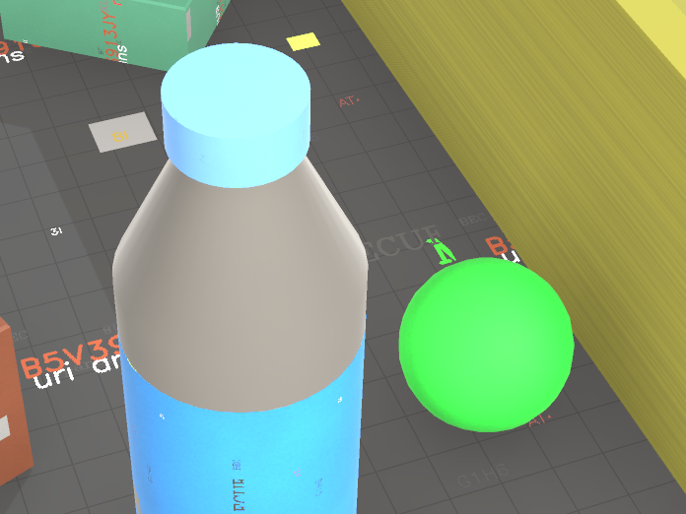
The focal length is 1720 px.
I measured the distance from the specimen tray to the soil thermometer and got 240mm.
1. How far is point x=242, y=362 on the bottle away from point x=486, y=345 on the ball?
The direct distance between point x=242, y=362 on the bottle and point x=486, y=345 on the ball works out to 119mm.
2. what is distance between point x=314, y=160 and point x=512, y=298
A straight line from point x=314, y=160 to point x=512, y=298 would be 131mm long.
